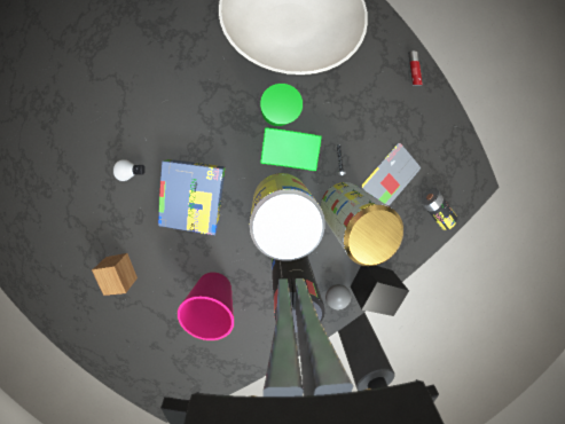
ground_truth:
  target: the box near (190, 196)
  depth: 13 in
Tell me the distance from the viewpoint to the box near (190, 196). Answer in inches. 13 in
